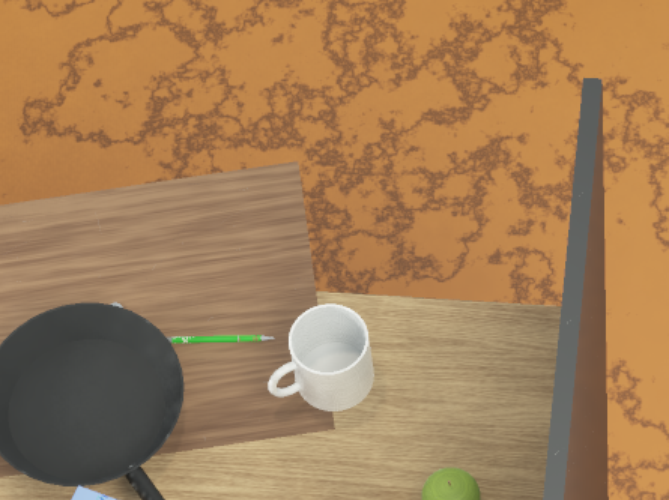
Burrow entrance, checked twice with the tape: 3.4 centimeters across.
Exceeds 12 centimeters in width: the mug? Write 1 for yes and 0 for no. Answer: 0
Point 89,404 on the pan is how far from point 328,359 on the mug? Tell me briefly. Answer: Somewhere around 28 centimeters.
